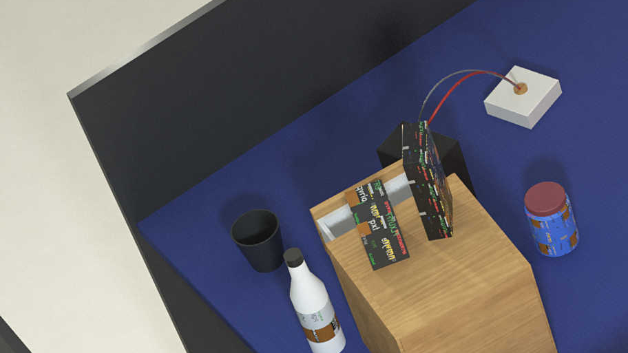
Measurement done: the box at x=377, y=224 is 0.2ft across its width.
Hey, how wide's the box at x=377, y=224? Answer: 0.2ft
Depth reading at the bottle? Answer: roughly 14.2ft
